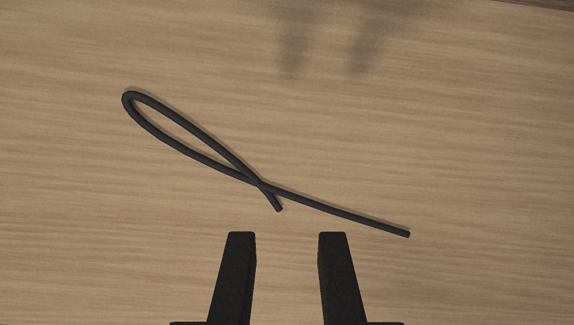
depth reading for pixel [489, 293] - 325 millimeters
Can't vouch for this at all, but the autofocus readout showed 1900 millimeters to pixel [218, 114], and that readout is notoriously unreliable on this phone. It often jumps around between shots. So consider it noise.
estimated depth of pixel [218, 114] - 236 millimeters
